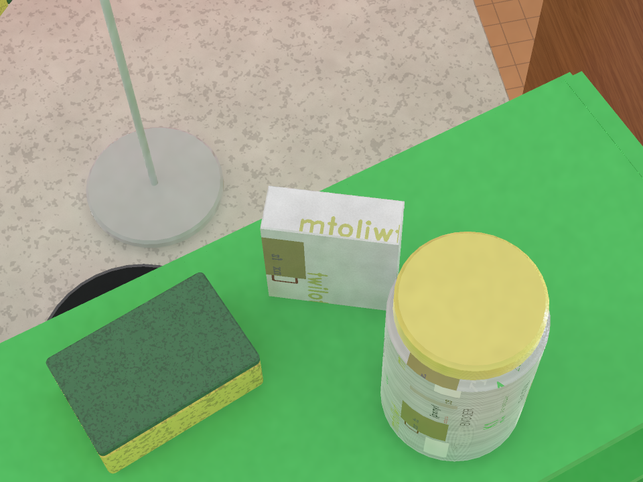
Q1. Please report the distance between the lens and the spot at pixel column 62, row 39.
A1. 56.4 inches.

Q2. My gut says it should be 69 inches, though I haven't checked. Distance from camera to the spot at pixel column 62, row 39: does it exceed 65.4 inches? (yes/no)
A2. No.

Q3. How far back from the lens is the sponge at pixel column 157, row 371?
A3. 25.4 inches.

